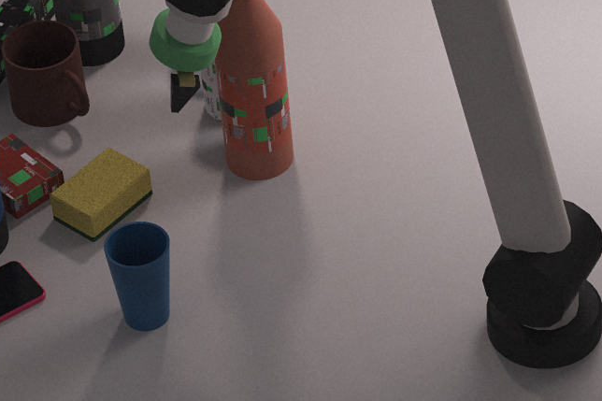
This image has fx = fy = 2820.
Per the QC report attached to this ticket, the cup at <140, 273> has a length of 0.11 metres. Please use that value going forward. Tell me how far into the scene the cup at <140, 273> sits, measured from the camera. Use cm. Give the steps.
True span = 11.0 cm, as given
Edge pixels: (136, 221), (136, 329)
Span in pixels = 329 − 221 = 108 px
Depth = focal length × true span ÷ span in pixels = 2820 × 11.0 ÷ 108 = 287.2 cm
